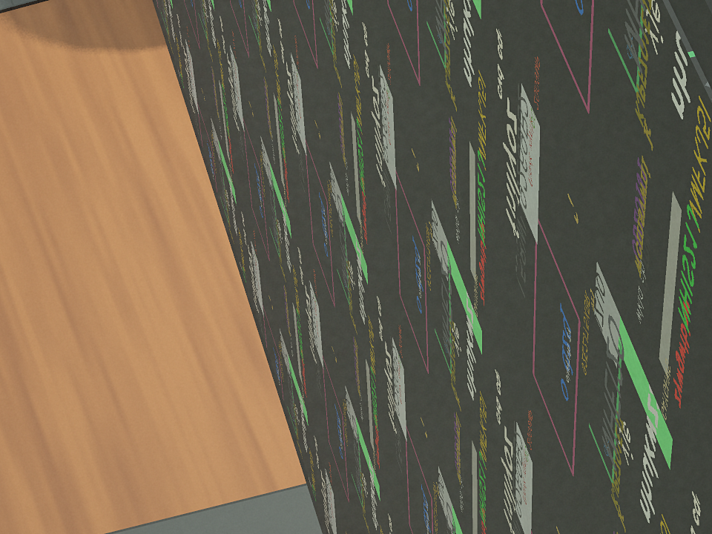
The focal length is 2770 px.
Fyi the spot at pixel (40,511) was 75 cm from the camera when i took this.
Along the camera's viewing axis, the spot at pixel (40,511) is 75 cm out.
